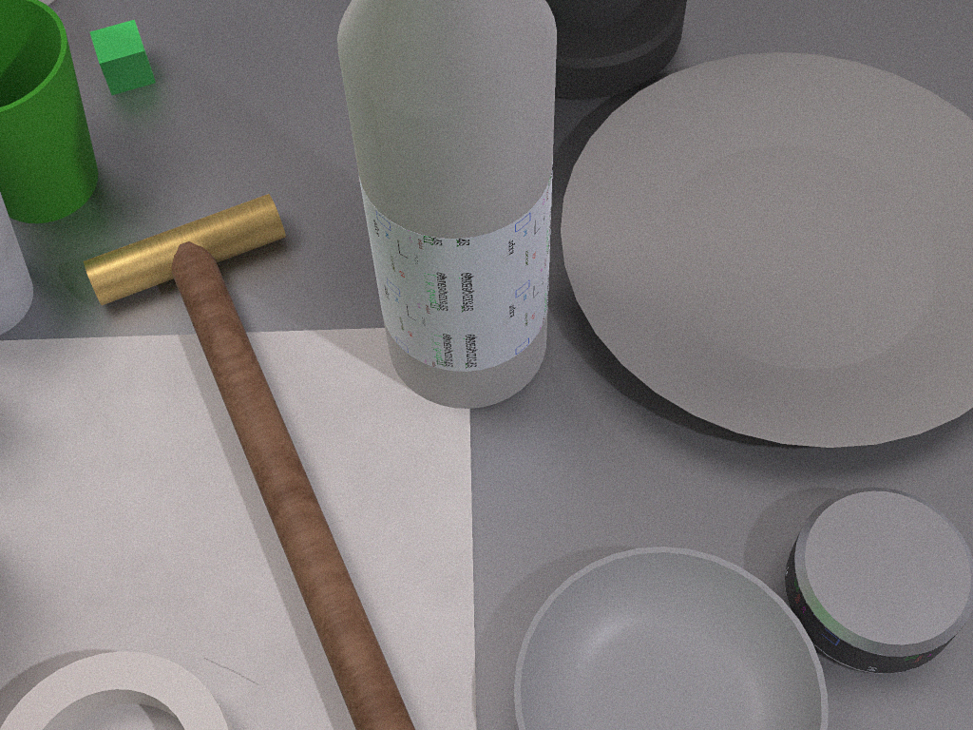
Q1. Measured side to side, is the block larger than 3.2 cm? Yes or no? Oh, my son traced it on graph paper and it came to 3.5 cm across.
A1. Yes.

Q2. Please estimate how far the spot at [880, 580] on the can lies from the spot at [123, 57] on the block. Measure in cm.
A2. Roughly 65 cm.

